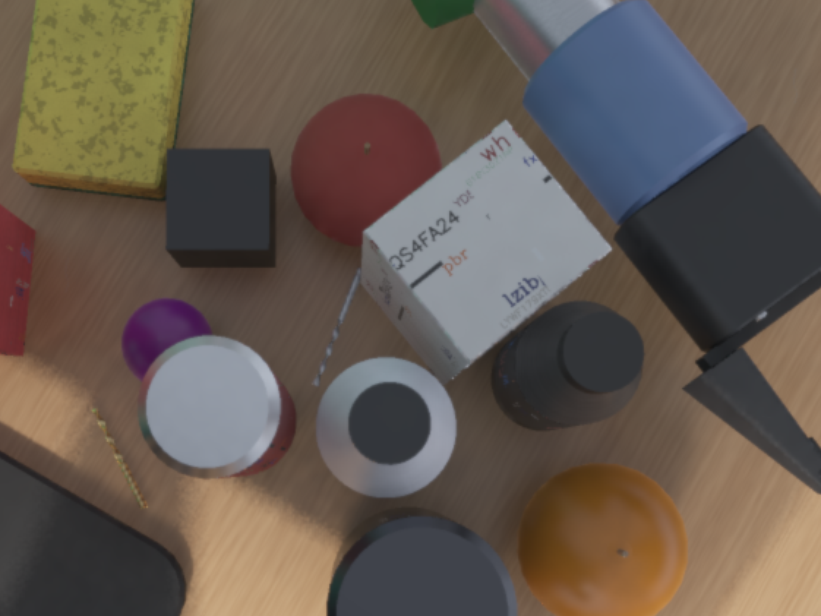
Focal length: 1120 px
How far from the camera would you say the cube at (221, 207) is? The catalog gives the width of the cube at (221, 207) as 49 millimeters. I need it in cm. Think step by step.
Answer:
Actual size ≈ 4.9 cm, as given
Edges: (167, 207), (275, 207)
Size in the image = 275 − 167 = 108 px
Depth = focal length × actual size ÷ size in the image = 1120 × 4.9 ÷ 108 = 50.8 cm
